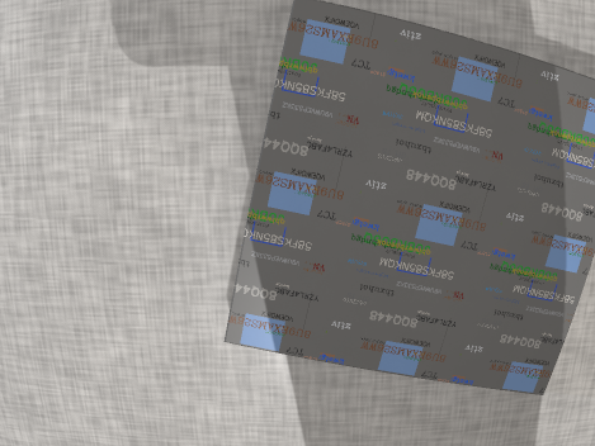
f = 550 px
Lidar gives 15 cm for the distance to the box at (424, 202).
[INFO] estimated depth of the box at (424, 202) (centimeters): 15
